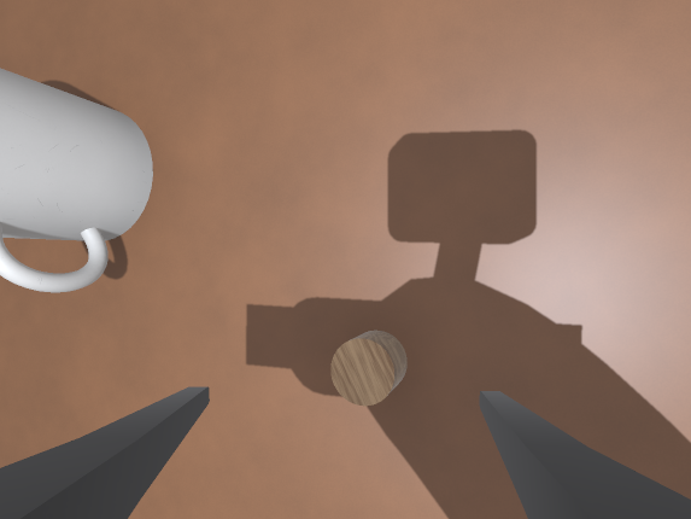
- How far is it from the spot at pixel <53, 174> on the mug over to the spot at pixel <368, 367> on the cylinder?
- 7.2 inches
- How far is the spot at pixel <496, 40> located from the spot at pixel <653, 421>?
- 7.5 inches
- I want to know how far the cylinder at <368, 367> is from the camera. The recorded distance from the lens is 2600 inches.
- It looks closer to 8.8 inches, so I'd double-check that 2600 inches.
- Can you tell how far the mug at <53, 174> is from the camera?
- 9.4 inches
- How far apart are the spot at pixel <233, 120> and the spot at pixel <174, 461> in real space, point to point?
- 8.3 inches
